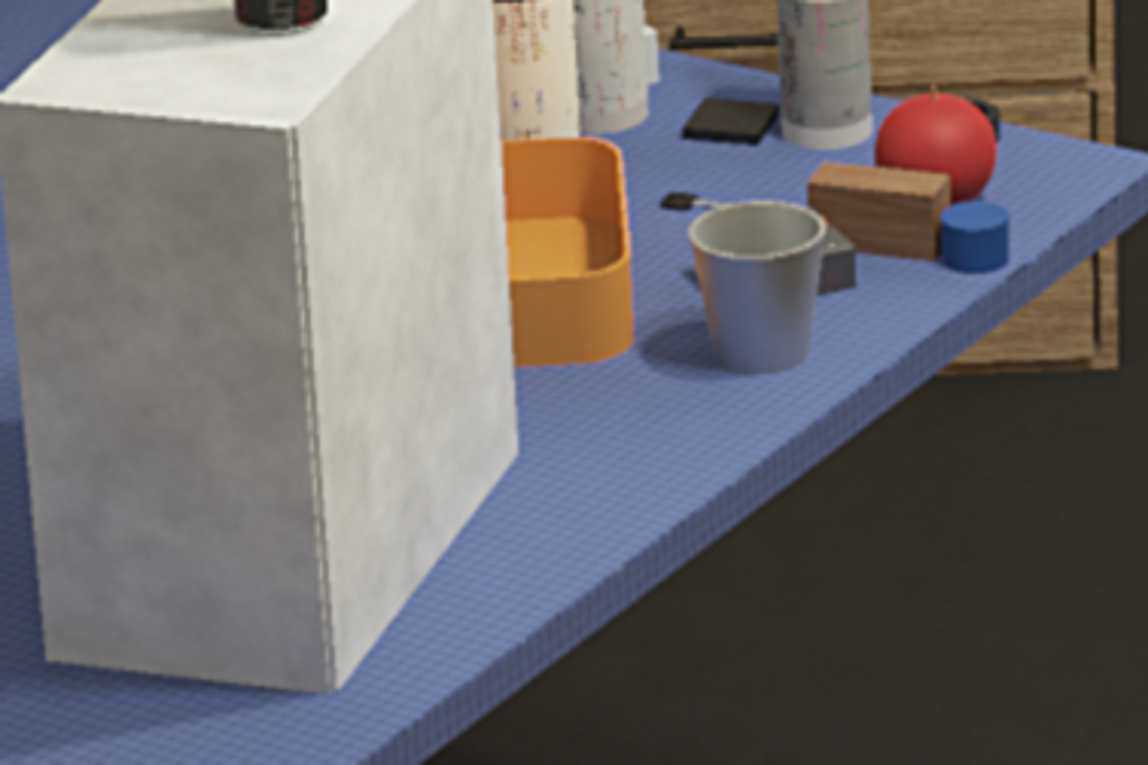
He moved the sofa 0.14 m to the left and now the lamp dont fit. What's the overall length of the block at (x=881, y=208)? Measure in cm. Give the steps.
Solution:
Depth ≈ 383.3 cm
Opposite edges: (809, 203), (939, 218)
Apparent size = √((939 − 809)² + (218 − 203)²) = 131 px
Focal length ≈ 5890 px
Actual size = depth × apparent size ÷ focal length = 383.3 × 131 ÷ 5890 = 8.5 cm
